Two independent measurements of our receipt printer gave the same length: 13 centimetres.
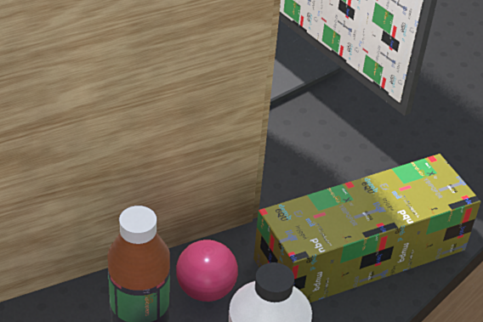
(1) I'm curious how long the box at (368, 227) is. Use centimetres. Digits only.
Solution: 21.2
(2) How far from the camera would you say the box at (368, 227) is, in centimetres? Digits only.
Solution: 95
